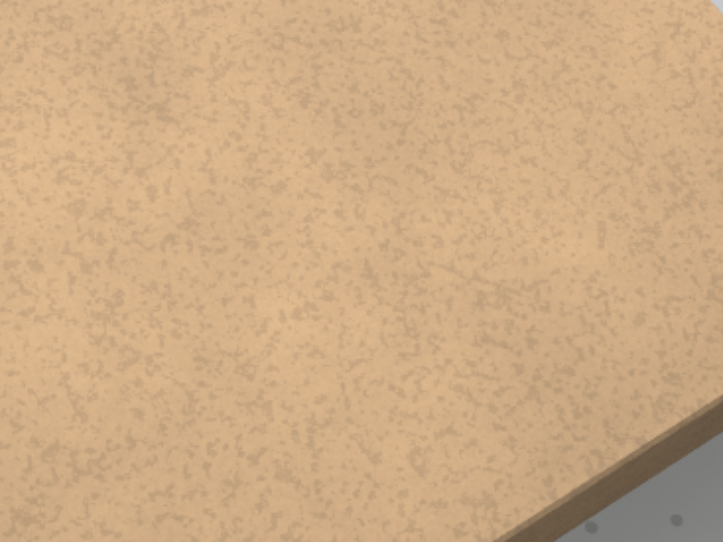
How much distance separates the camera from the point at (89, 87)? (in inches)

10.2 inches.

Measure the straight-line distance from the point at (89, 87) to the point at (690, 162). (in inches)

3.9 inches.

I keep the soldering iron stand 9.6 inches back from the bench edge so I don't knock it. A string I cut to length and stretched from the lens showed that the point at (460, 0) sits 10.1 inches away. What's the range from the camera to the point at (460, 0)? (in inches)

10.1 inches.

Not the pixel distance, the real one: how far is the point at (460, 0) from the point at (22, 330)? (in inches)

3.5 inches.

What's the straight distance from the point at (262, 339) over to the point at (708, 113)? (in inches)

3.2 inches.

